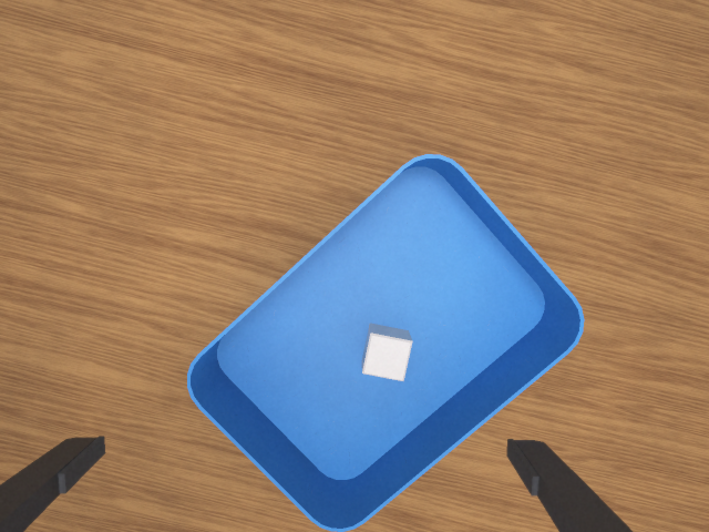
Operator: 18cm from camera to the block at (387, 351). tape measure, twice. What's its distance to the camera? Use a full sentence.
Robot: Along the camera's viewing axis, the block at (387, 351) is 18cm out.
